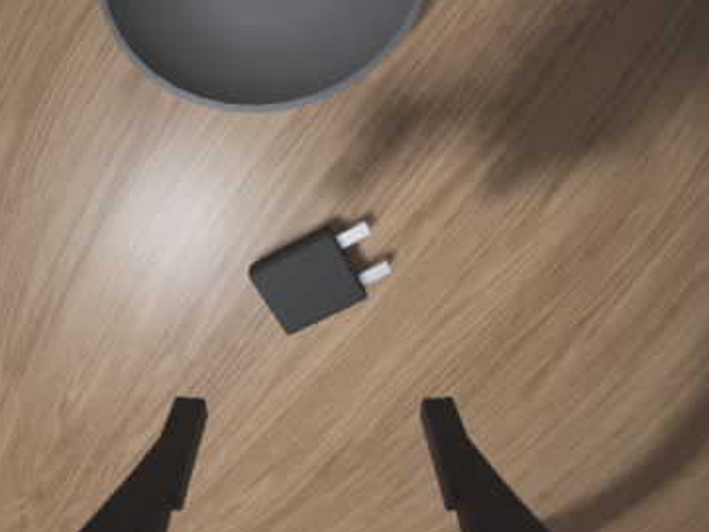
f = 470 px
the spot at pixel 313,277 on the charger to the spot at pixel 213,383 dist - 9.6 cm
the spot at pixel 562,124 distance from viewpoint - 20.9 cm
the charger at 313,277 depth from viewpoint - 21.4 cm
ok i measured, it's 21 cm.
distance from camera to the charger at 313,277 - 21 cm
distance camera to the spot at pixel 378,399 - 25.8 cm
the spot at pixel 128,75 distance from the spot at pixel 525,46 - 18.3 cm
